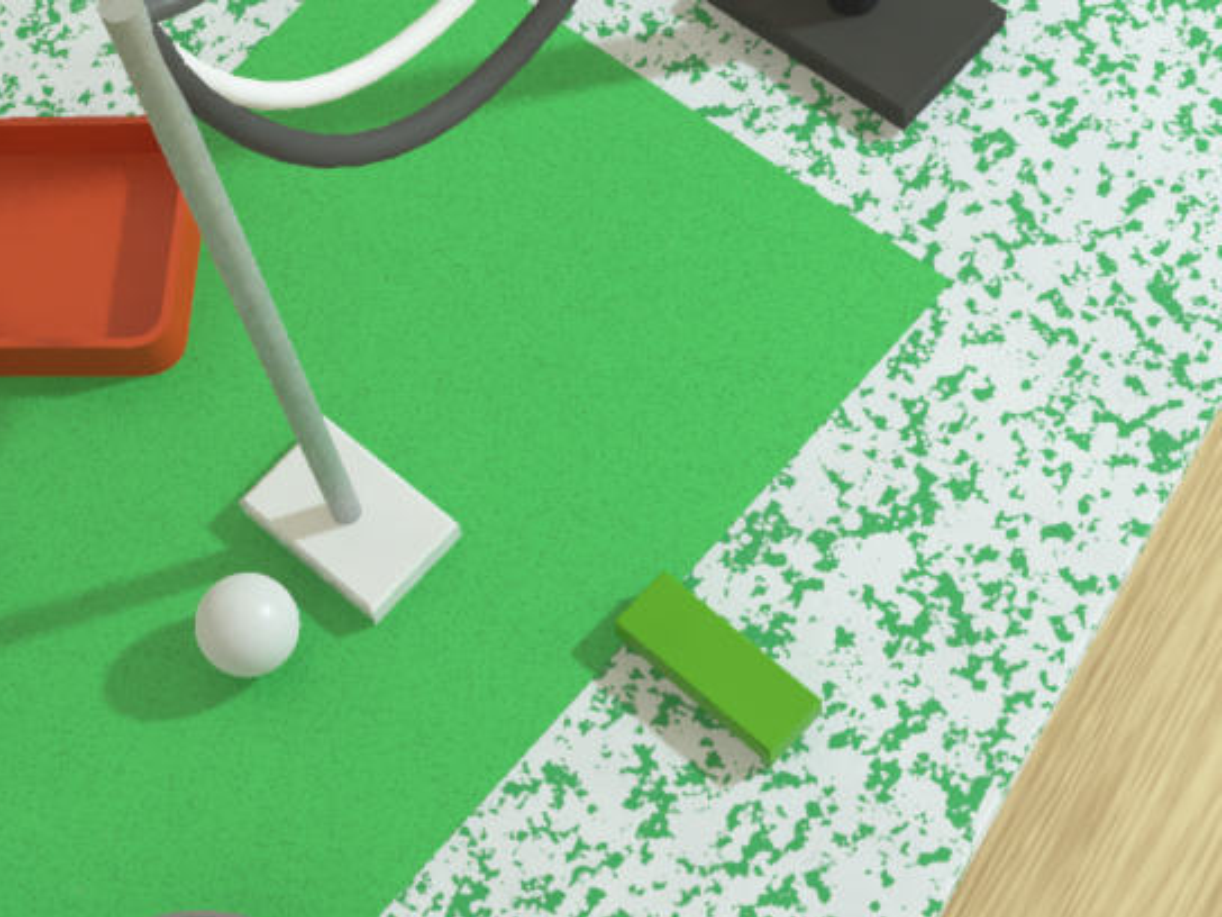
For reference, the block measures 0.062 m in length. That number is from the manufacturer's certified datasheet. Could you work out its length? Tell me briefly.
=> 0.062 m.
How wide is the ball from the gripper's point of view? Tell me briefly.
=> 0.029 m
